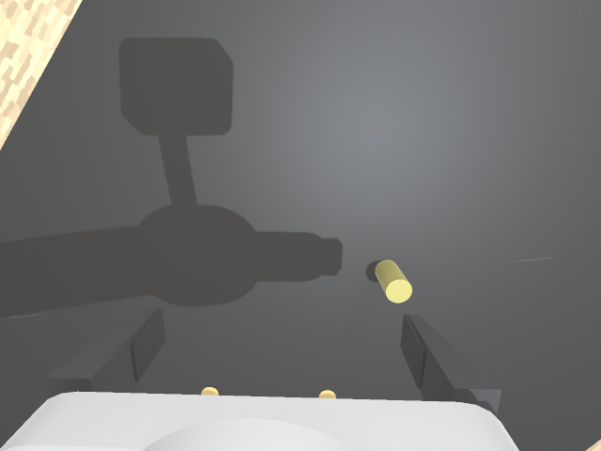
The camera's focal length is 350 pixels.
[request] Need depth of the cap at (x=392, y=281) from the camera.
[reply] Somewhere near 219 mm.
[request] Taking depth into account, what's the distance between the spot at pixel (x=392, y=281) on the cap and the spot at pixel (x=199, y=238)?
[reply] Just about 132 mm.
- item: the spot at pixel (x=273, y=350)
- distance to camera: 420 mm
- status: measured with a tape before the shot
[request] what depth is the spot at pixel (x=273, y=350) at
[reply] The depth is 420 mm.
